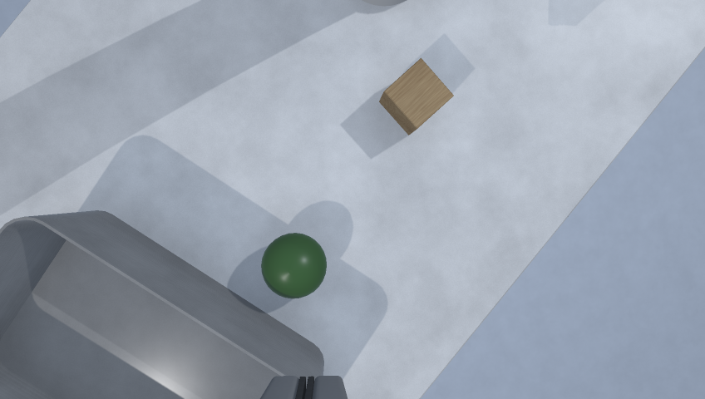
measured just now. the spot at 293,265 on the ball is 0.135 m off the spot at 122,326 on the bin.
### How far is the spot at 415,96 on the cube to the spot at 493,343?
Roughly 0.778 m.

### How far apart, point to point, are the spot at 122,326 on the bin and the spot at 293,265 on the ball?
0.135 m.

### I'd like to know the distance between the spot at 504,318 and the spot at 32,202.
Roughly 0.851 m.

